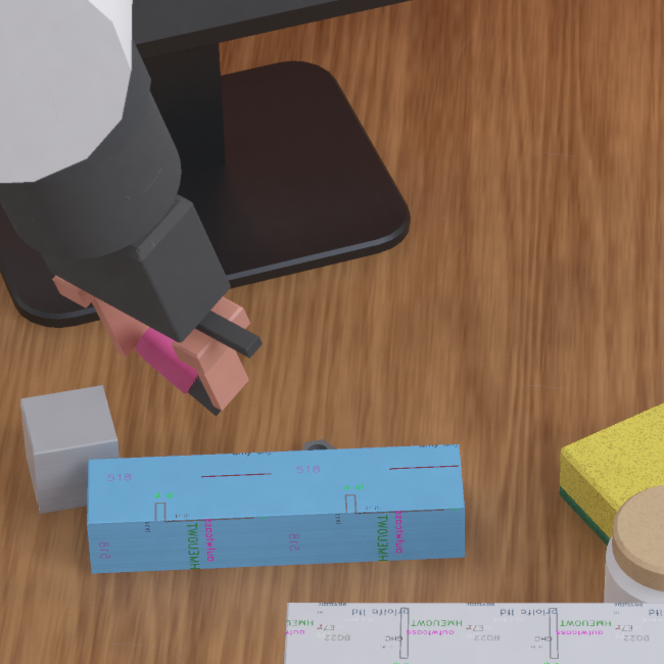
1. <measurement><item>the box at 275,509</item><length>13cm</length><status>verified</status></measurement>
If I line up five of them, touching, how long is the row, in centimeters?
65cm.
